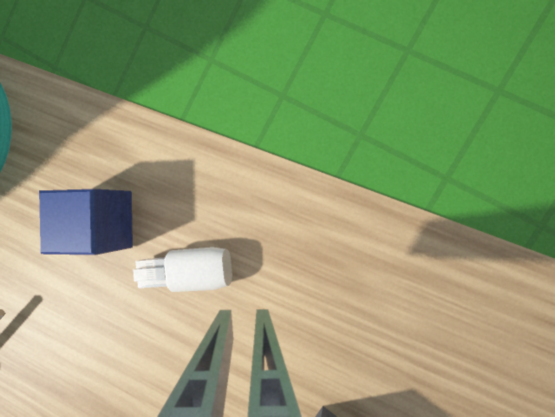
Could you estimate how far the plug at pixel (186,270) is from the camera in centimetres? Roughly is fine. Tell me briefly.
15 cm from the camera.
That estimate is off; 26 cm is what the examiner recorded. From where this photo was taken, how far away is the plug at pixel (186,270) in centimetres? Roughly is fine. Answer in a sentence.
The answer is 26 cm.
